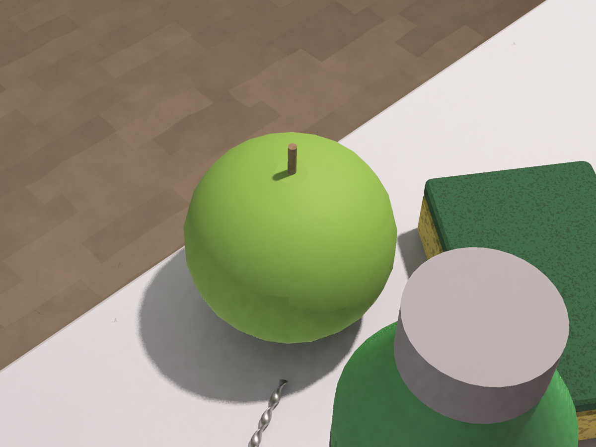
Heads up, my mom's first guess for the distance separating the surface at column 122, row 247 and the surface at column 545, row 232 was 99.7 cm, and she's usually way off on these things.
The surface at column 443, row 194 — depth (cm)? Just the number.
32.6
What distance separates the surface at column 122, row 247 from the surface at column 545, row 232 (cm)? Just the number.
122.8
